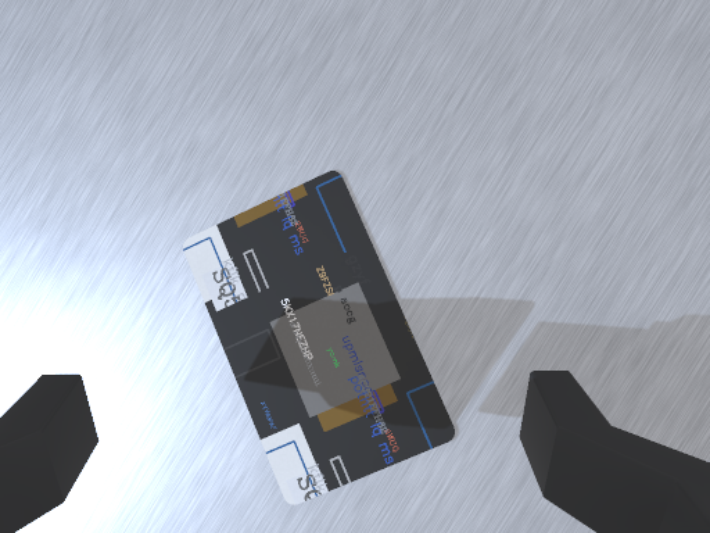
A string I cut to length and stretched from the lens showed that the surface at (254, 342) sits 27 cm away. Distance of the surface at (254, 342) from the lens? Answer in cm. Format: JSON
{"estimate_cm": 27}
